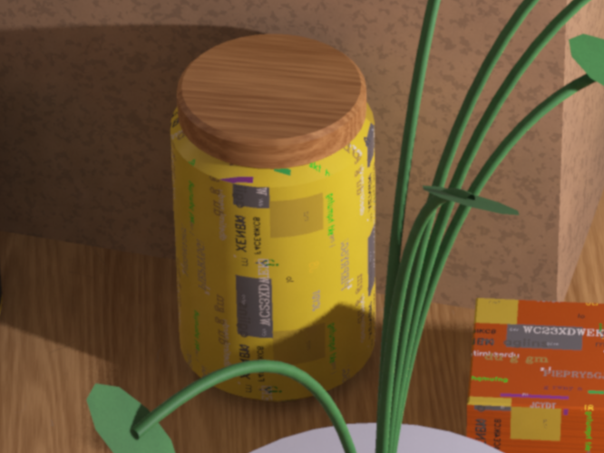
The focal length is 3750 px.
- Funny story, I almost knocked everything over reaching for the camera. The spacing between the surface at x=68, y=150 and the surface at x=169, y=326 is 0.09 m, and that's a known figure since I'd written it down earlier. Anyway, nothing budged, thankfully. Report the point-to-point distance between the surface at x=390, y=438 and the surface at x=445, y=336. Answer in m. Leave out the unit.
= 0.34
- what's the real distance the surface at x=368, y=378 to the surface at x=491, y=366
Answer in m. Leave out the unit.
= 0.13
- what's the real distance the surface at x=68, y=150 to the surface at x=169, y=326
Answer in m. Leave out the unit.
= 0.09
